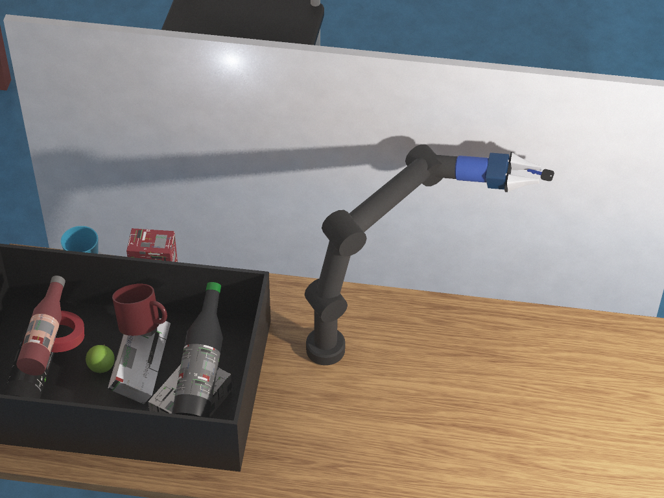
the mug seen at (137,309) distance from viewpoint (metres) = 3.19
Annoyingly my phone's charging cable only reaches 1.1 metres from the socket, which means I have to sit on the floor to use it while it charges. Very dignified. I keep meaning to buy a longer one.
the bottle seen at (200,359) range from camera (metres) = 3.11
